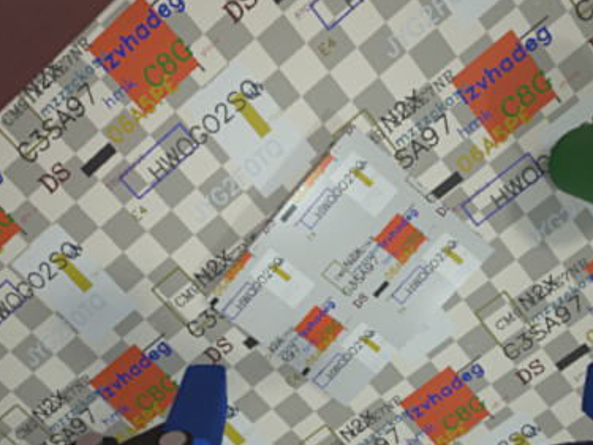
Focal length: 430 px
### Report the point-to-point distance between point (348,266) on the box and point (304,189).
2.5 inches.

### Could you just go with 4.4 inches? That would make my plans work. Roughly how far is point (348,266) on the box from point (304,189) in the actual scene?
2.5 inches.

